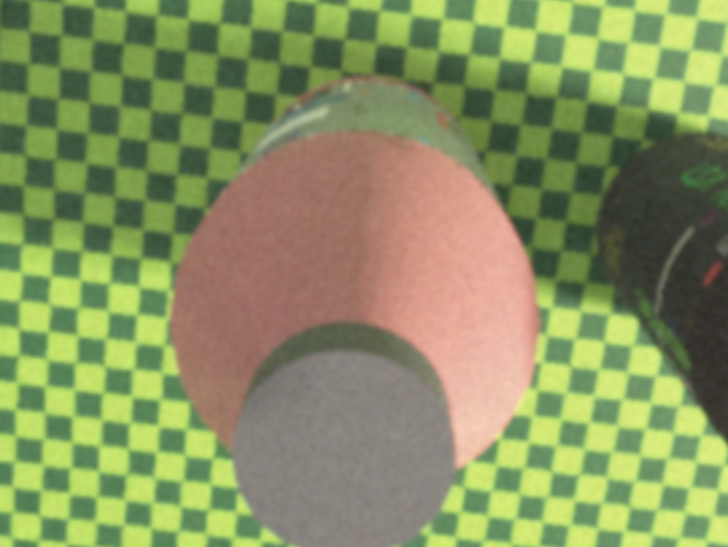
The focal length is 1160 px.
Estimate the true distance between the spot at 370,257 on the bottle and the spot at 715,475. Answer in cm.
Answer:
21.6 centimeters.
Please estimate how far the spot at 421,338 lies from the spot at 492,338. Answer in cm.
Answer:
2.1 centimeters.
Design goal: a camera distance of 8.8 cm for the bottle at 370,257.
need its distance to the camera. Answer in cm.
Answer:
17.9 centimeters.
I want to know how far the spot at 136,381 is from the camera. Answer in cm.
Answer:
35 centimeters.
